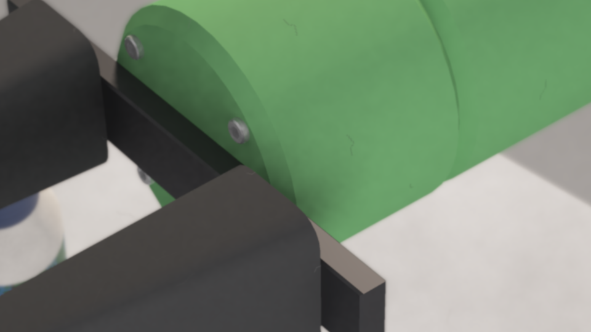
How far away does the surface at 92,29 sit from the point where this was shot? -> Approx. 192.9 cm
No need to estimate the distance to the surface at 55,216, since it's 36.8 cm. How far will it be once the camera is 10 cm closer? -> 26.8 cm
